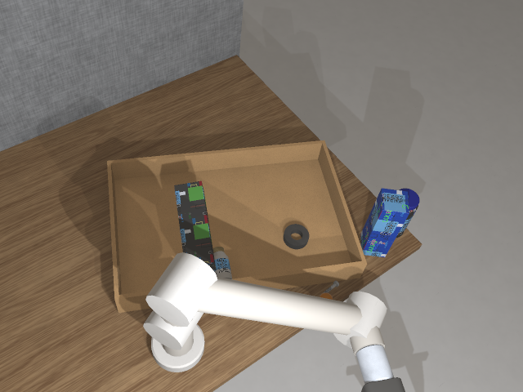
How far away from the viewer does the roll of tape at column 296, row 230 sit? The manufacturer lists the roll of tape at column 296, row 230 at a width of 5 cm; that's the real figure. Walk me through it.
Physical size ≈ 5.0 cm, as given
Edge pixels: (283, 236), (308, 236)
Size in the image = 308 - 283 = 25 px
Focal length ≈ 560 px
Distance = focal length · physical size / size in the image = 560 · 5.0 / 25 = 112.0 cm
